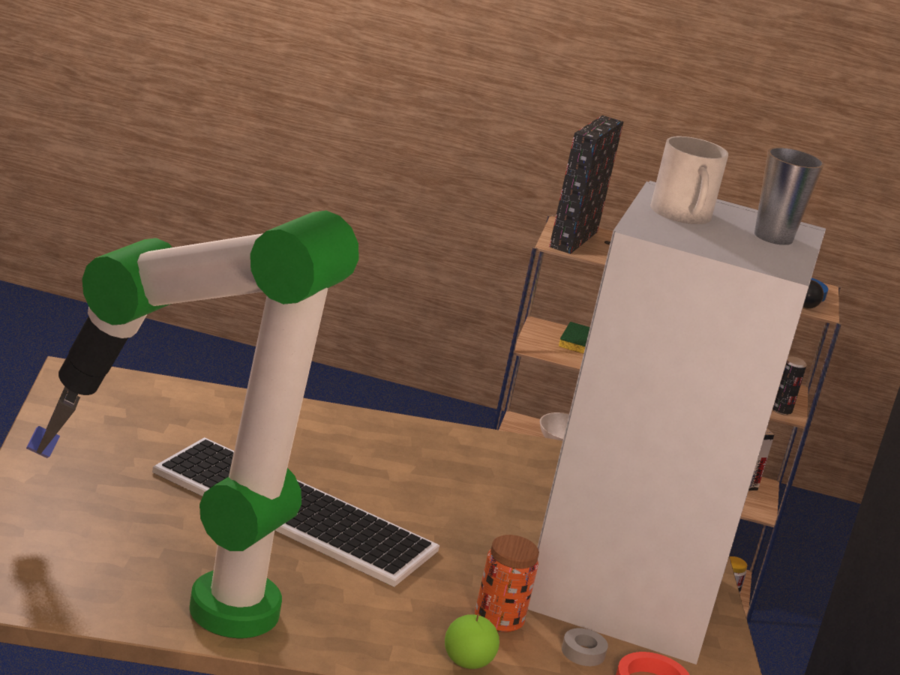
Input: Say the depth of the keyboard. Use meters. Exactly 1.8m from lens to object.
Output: 1.8m
